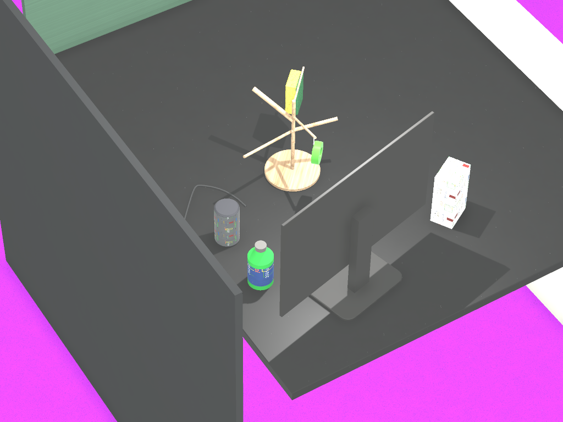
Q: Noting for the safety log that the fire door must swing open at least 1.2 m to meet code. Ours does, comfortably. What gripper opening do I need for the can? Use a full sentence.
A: The width of the can is 0.06 m.
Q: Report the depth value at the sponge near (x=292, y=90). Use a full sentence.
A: Relative to the camera, the sponge near (x=292, y=90) sits at a depth of 4.94 m.
